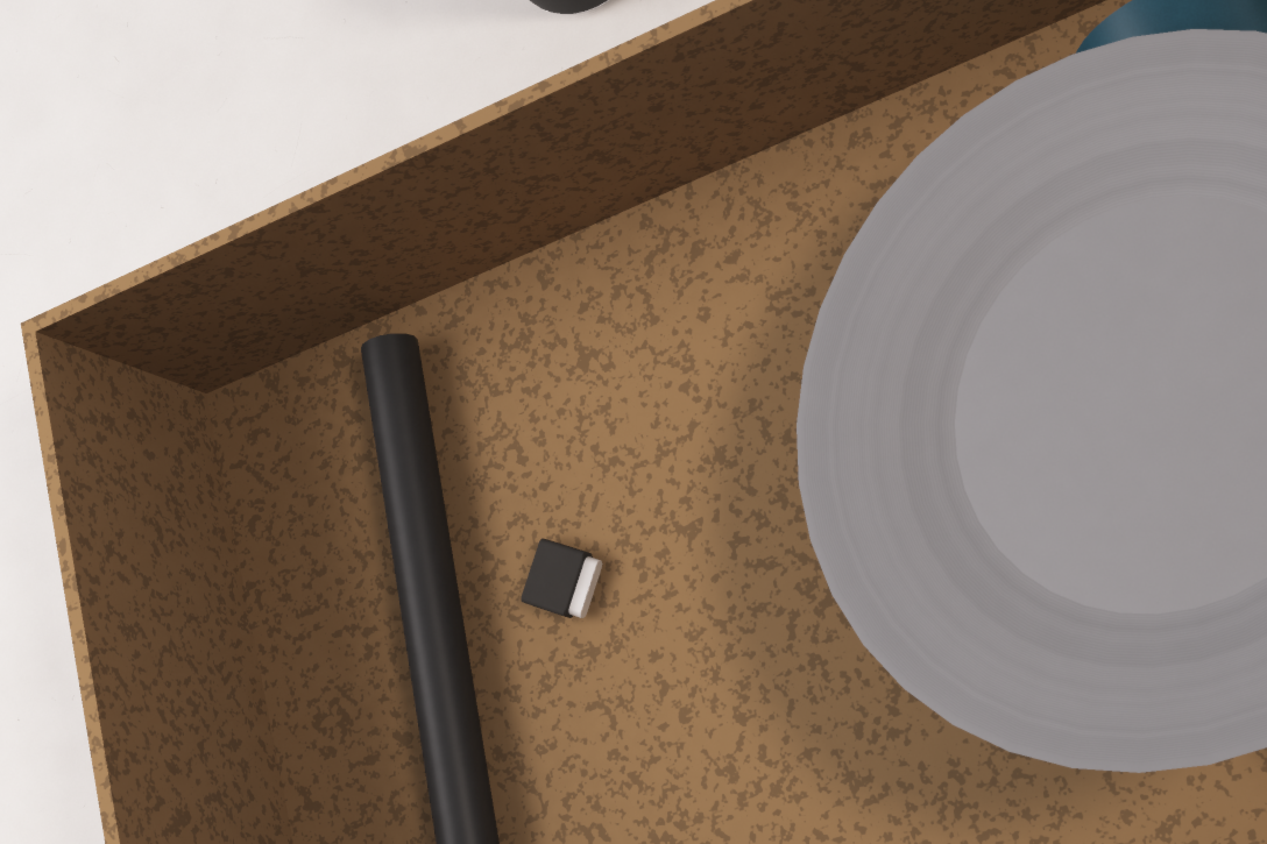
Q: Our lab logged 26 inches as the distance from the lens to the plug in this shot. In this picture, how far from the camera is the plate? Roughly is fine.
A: 21 inches
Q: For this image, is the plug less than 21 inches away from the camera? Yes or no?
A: no
